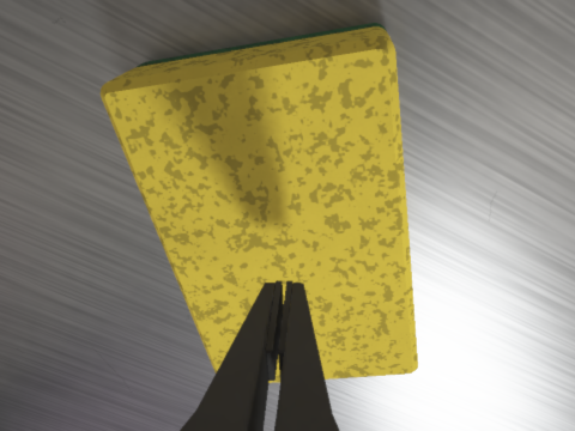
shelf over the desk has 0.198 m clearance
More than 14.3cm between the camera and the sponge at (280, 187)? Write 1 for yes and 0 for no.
0

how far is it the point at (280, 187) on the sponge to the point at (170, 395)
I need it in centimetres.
13.2cm.

